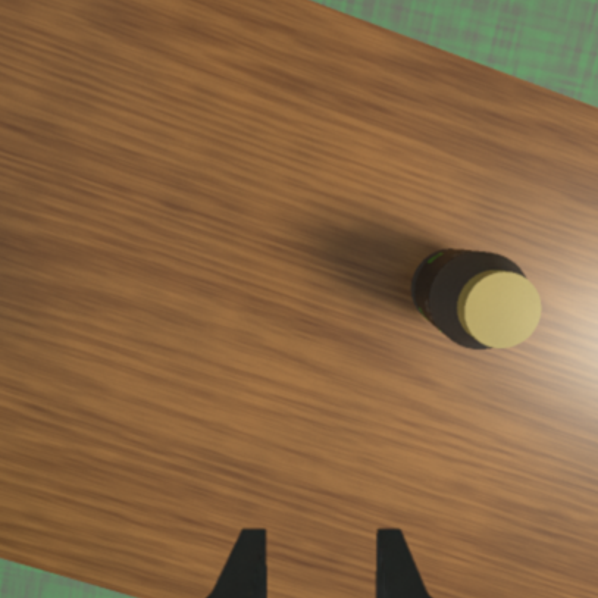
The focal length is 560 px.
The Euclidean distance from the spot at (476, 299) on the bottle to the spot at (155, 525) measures 24.3 centimeters.
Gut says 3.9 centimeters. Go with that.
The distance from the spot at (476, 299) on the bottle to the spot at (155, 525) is 24.3 centimeters.
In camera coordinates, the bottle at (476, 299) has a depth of 21.5 centimeters.
